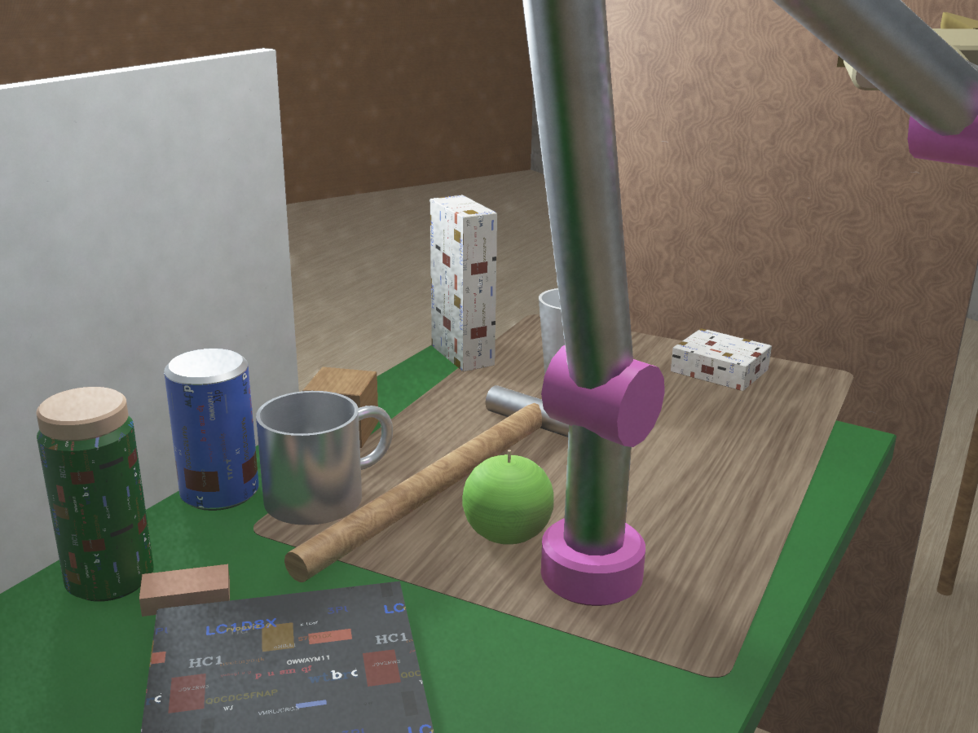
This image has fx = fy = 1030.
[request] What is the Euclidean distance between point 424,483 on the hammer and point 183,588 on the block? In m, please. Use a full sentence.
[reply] The direct distance between point 424,483 on the hammer and point 183,588 on the block works out to 0.213 m.
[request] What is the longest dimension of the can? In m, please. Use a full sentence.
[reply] The longest visible dimension of the can is 0.133 m.
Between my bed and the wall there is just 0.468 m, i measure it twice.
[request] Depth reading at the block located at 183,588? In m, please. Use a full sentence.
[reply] The camera is separated from the block located at 183,588 by 0.733 m.
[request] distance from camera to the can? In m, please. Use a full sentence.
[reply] Relative to the camera, the can sits at a depth of 0.822 m.
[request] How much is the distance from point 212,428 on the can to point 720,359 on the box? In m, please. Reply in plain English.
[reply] Straight-line distance, point 212,428 on the can to point 720,359 on the box: 0.539 m.
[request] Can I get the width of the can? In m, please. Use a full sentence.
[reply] The true width of the can is 0.063 m.
